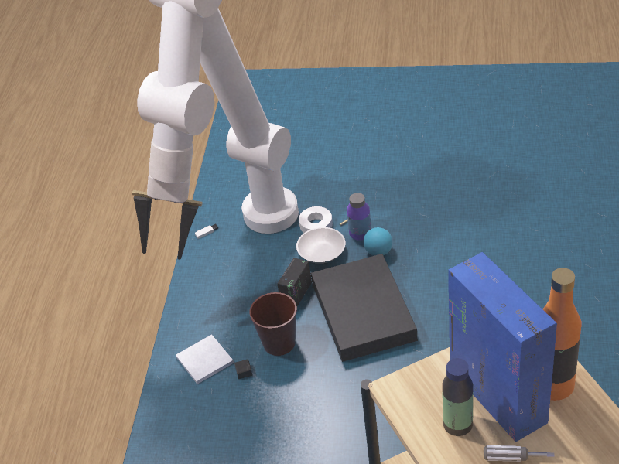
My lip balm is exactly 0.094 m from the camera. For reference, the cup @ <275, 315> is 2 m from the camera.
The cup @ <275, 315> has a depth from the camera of 2 m.
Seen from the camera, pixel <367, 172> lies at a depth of 2.32 m.
